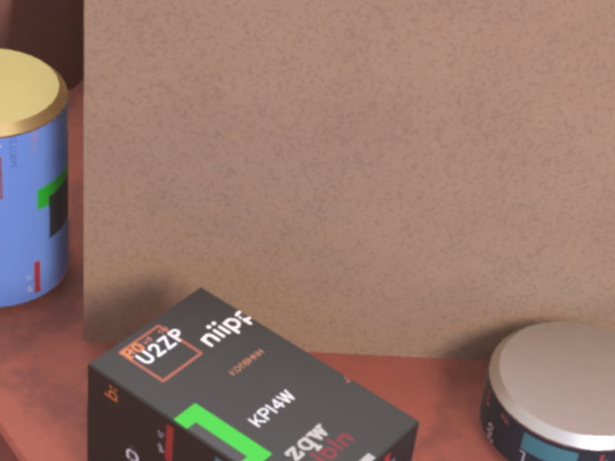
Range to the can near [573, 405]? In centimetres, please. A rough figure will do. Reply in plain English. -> That's 66 cm.
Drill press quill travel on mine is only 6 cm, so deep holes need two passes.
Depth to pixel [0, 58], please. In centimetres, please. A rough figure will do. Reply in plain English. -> 70 cm.
